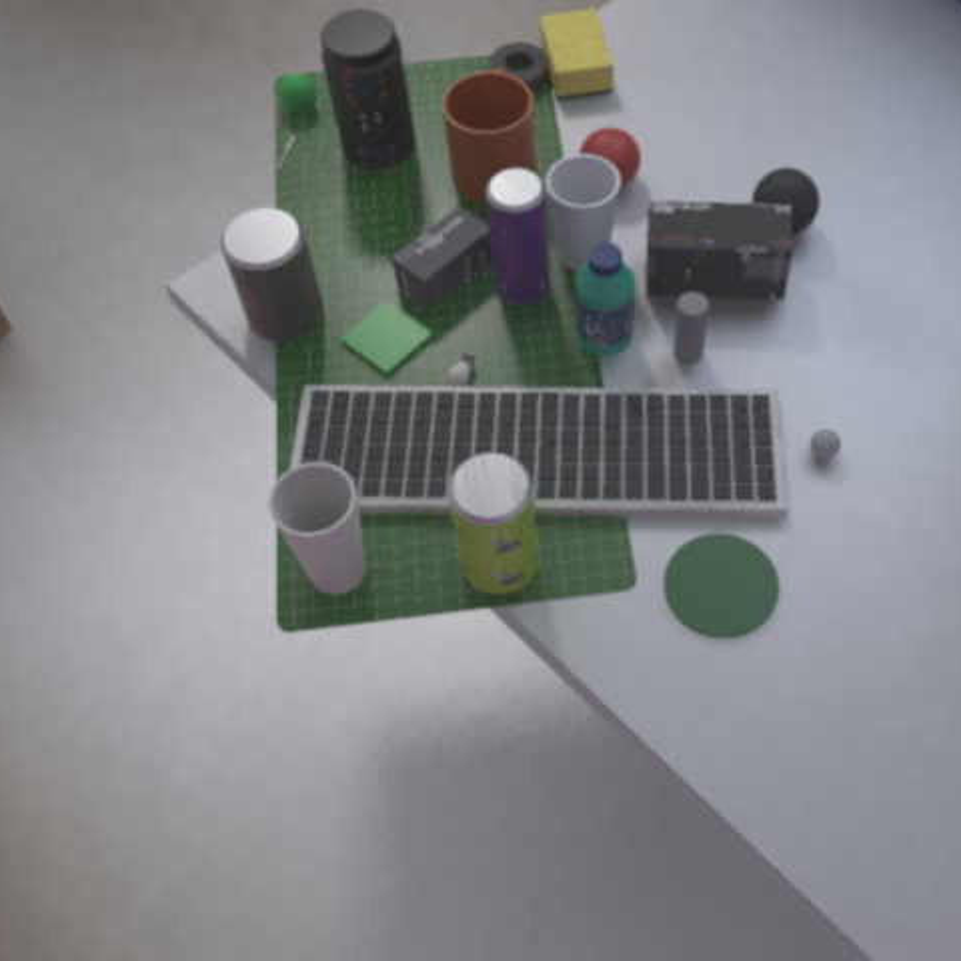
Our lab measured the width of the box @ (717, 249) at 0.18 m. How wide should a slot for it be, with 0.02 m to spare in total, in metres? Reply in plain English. Going by the figure you gave, it's 0.2 m.
